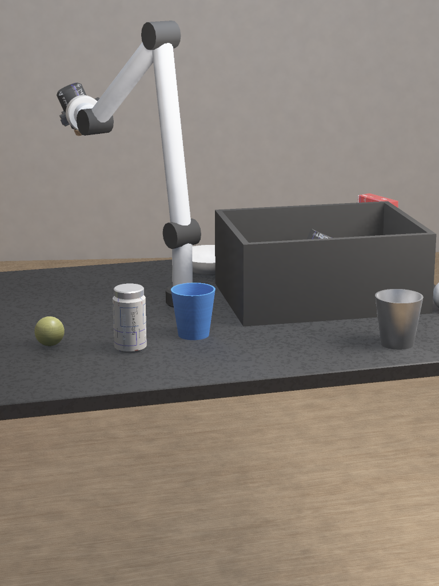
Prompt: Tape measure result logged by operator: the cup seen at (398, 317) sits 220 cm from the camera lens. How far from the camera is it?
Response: 220 cm

